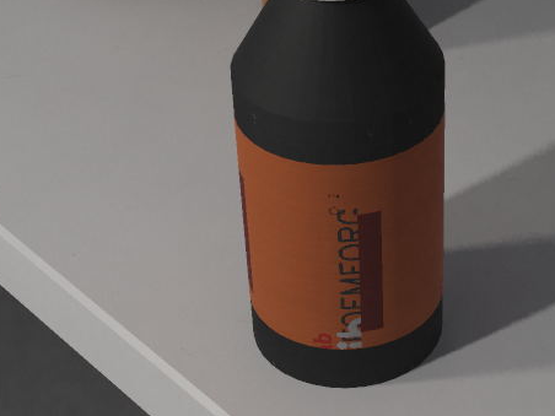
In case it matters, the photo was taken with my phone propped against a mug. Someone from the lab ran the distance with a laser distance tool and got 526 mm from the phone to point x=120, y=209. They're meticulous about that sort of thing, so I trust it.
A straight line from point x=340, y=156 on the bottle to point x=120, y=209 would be 142 mm long.
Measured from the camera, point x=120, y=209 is 526 mm away.
